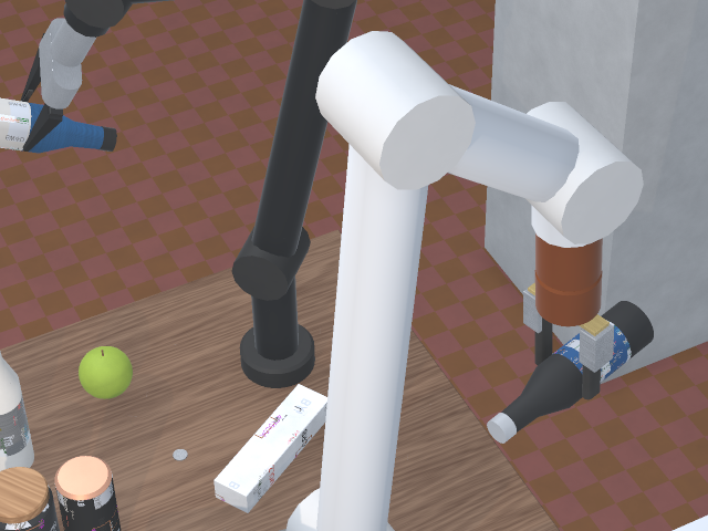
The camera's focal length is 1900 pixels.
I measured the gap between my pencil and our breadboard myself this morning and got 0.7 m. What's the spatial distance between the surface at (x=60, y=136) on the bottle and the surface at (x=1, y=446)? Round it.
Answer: Taking depth into account, the surface at (x=60, y=136) on the bottle and the surface at (x=1, y=446) are 0.4 m apart.
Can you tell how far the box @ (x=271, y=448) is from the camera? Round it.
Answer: Measured from the camera, the box @ (x=271, y=448) is 2.3 m away.
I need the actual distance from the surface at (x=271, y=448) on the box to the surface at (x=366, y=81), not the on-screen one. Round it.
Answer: Taking depth into account, the surface at (x=271, y=448) on the box and the surface at (x=366, y=81) are 0.7 m apart.
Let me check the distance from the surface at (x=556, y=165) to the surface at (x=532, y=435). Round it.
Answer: Between the surface at (x=556, y=165) and the surface at (x=532, y=435), the distance is 1.6 m.
